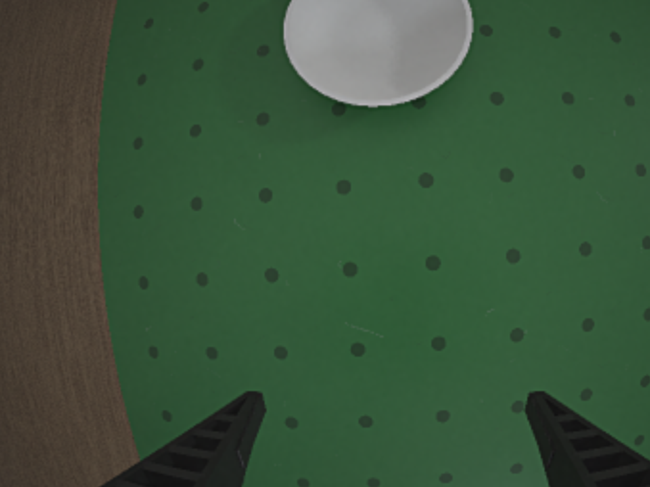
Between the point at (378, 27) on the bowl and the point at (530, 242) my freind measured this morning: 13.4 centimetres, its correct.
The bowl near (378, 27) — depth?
18.7 centimetres from the camera.
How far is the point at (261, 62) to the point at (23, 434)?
I get 165.2 centimetres.
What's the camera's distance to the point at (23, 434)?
That's 111.7 centimetres.
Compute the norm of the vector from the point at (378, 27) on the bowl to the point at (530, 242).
Based on your figure, 13.4 centimetres.
